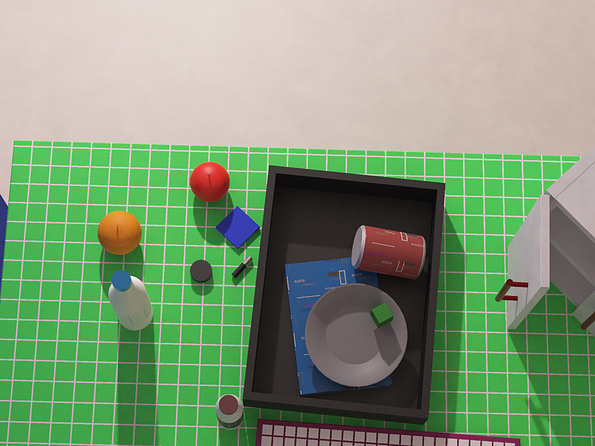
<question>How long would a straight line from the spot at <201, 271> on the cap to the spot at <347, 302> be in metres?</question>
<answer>0.26</answer>
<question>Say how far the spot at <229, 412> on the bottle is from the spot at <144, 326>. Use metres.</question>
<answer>0.25</answer>
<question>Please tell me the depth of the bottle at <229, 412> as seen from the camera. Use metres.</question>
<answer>2.1</answer>
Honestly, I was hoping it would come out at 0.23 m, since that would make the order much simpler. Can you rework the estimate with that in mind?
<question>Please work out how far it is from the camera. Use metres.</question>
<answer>2.1</answer>
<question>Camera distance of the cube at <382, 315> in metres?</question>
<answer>2.2</answer>
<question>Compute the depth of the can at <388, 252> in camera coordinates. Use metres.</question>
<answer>2.21</answer>
